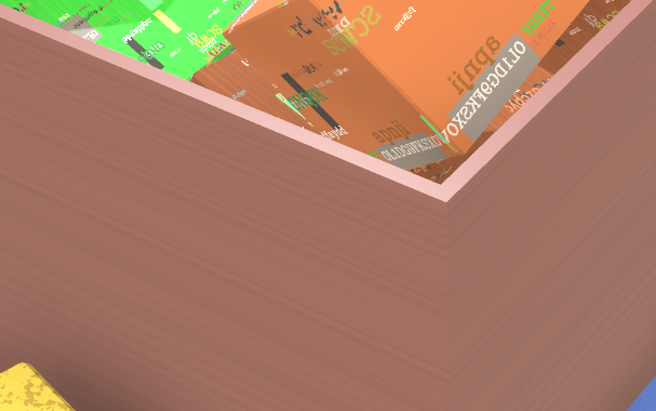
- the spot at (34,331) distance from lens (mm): 740
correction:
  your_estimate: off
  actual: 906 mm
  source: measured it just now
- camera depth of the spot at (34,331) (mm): 906
